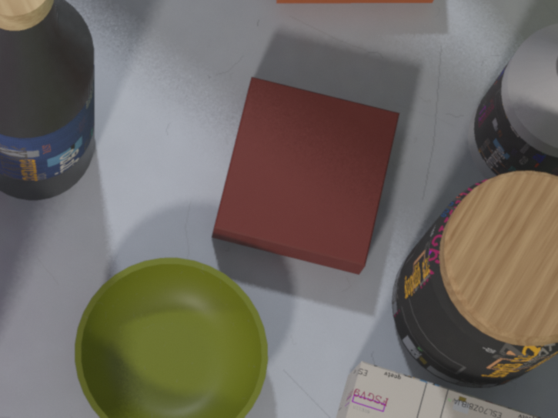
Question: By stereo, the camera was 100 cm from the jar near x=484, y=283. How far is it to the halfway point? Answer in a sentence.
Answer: Going by the figure you gave, it's 50 cm.

